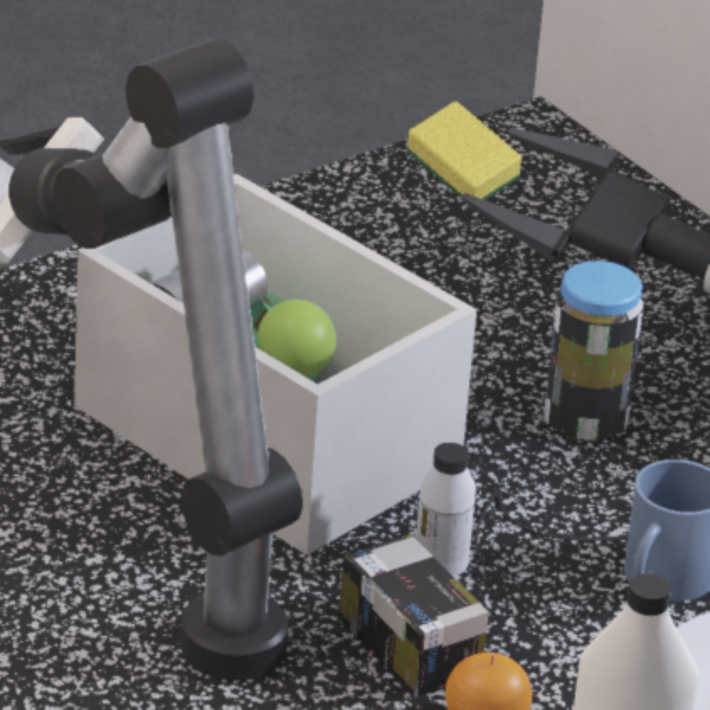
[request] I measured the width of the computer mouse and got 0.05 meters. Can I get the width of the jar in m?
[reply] Looks like 0.07 meters.
